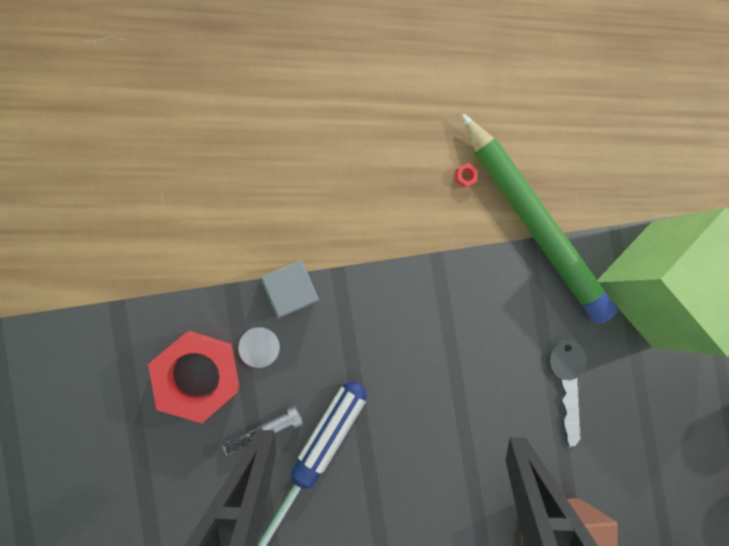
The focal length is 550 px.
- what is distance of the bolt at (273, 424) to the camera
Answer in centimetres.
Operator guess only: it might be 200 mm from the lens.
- 23.7 centimetres
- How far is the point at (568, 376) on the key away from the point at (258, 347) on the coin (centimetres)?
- 15 centimetres
